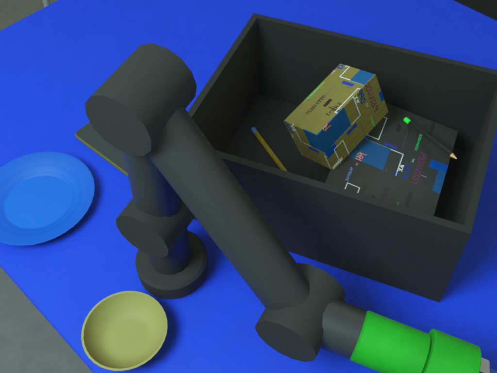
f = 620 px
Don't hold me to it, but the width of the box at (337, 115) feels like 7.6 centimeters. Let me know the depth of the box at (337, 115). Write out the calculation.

Physical size: about 10.0 cm
Edge pixels: (313, 90), (362, 138)
Apparent size = sqrt((362 - 313)^2 + (138 - 90)^2) = 69 px
Depth = focal length * physical size / apparent size = 620 * 10.0 / 69 = 89.9 cm
